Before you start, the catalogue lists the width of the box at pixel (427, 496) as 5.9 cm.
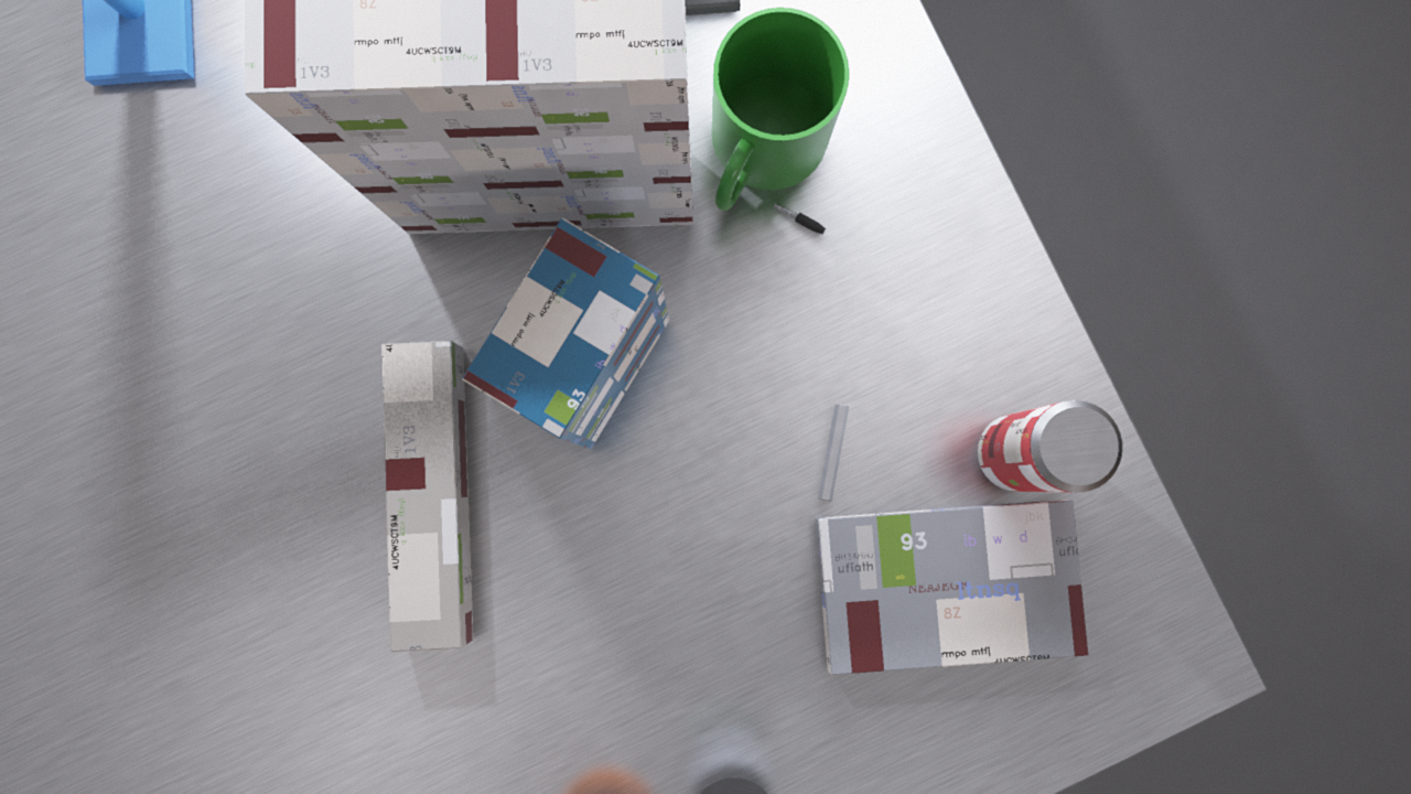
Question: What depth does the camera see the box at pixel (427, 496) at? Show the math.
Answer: Physical span ≈ 5.9 cm (from the question)
Opposite edges: (385, 497), (467, 494)
Span in pixels = √((467 − 385)² + (497 − 494)²) = 82 px
Focal length ≈ 1120 px
Distance = focal length × physical span ÷ span in pixels = 1120 × 5.9 ÷ 82 = 80.6 cm
